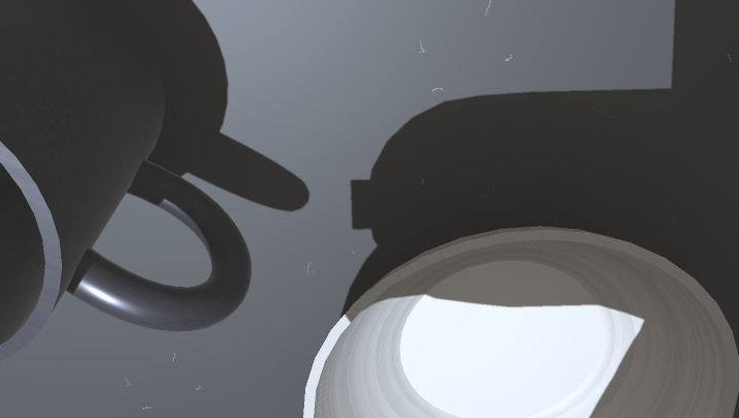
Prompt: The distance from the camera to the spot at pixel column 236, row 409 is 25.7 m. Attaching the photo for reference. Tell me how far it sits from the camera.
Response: That 25.7 m doesn't fit this picture. I'd estimate 25.7cm.

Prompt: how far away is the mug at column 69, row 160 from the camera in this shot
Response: 13.9cm

